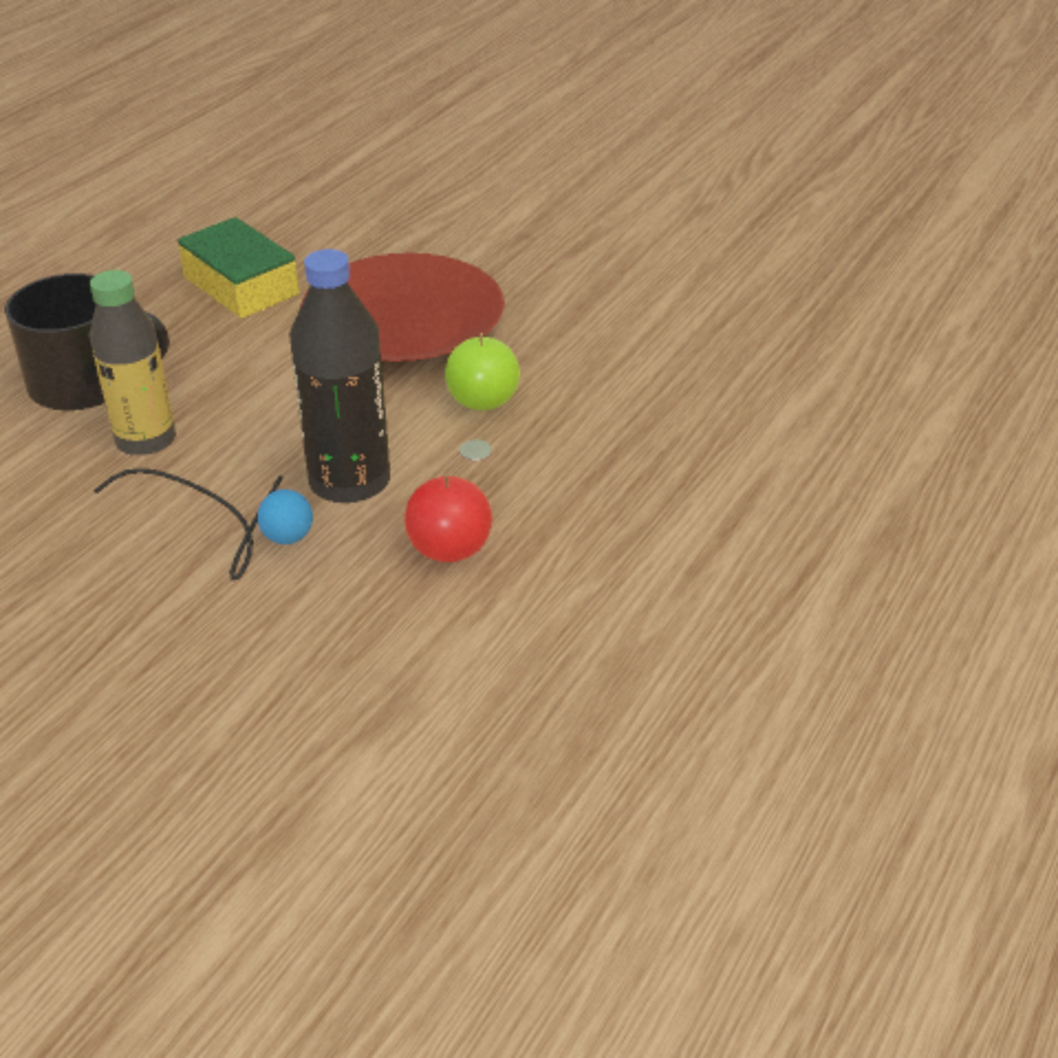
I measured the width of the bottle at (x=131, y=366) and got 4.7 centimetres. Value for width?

4.7 centimetres.

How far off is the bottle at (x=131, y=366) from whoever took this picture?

106.5 centimetres.

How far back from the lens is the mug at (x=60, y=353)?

112.8 centimetres.

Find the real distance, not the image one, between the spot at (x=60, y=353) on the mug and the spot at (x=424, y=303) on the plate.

32.2 centimetres.

